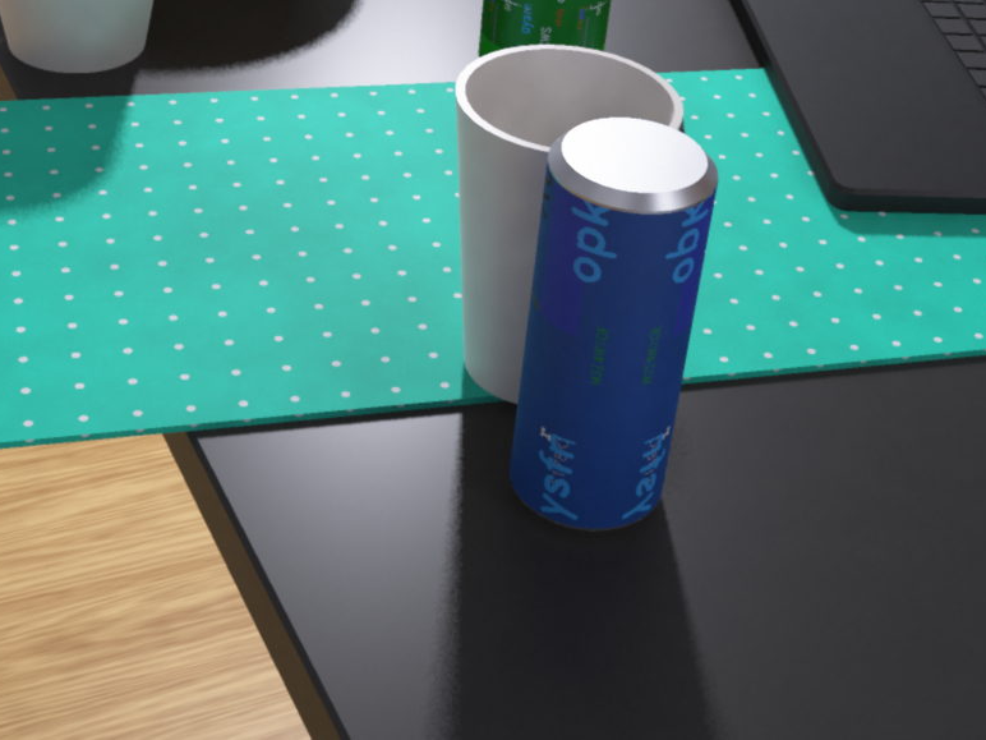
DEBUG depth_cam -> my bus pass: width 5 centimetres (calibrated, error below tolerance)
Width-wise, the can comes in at 5 centimetres.
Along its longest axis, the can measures 14 centimetres.
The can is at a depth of 56 centimetres.
